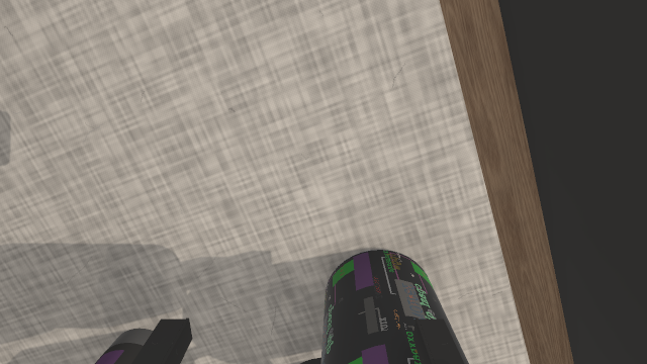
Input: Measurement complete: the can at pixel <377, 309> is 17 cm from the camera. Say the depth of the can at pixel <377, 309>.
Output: 17 cm from the camera.
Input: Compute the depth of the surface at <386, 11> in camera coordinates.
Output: Depth: 19 cm.
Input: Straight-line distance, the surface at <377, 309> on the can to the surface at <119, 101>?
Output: 20 cm
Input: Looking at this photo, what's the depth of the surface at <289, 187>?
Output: It's 23 cm away.
